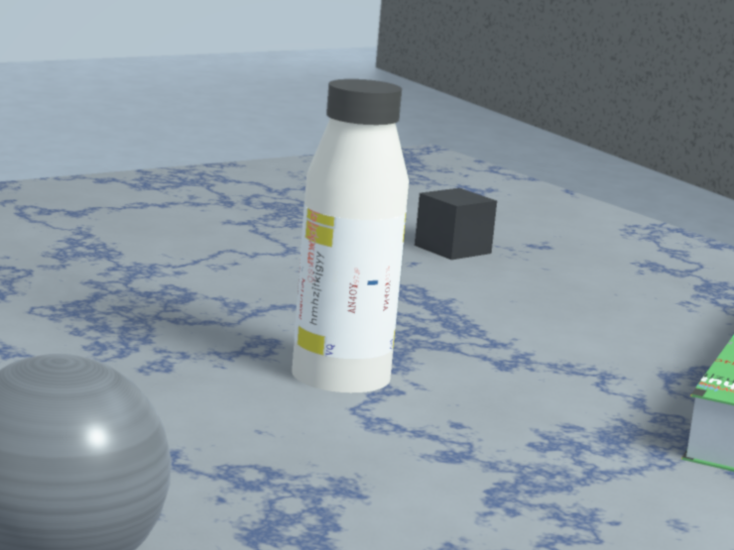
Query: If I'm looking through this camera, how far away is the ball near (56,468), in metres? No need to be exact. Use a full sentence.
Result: The z-distance from the camera to the ball near (56,468) is 0.47m.
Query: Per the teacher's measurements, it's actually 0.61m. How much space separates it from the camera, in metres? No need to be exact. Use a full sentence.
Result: The camera sees the ball near (56,468) at a depth of 0.61m.
